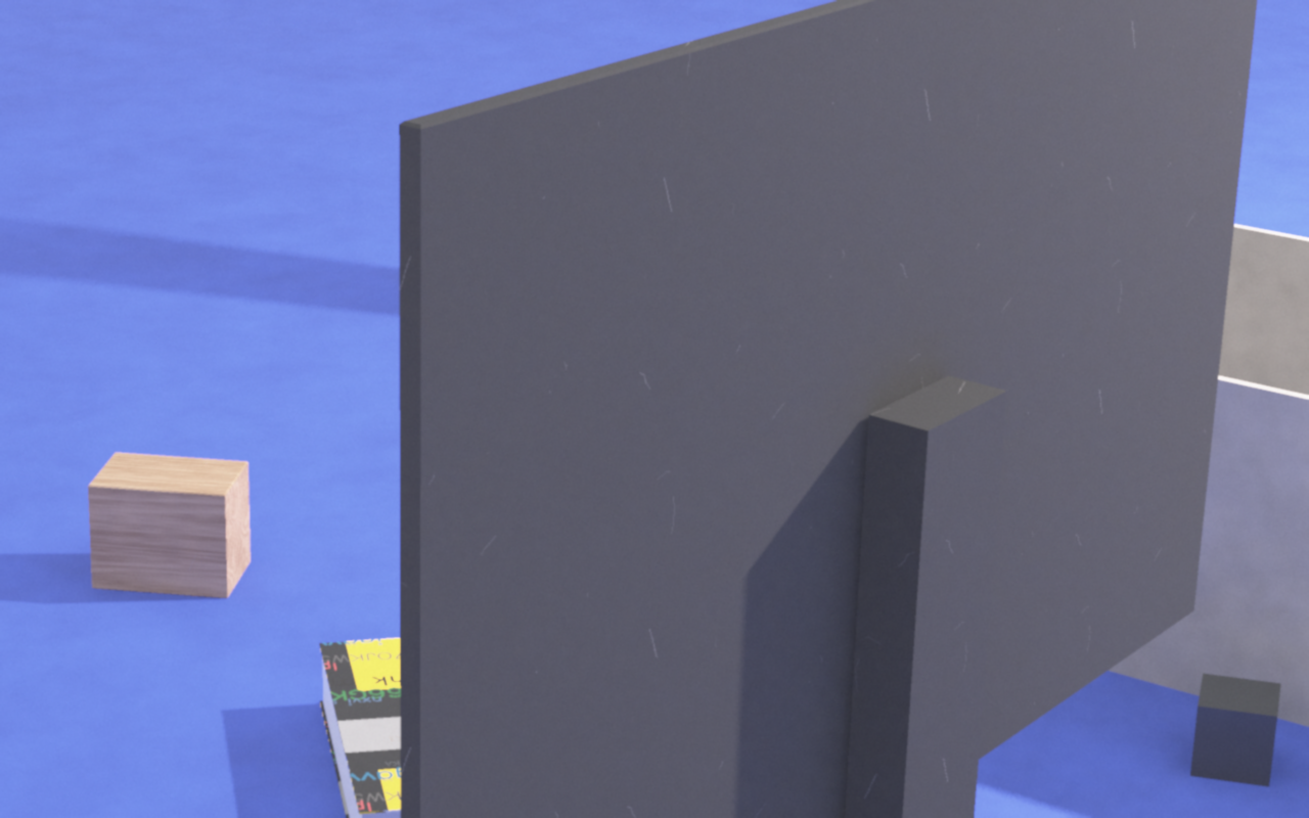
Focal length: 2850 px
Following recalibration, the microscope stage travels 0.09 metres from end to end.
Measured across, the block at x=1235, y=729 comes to 0.04 metres.
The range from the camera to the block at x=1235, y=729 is 1.36 metres.
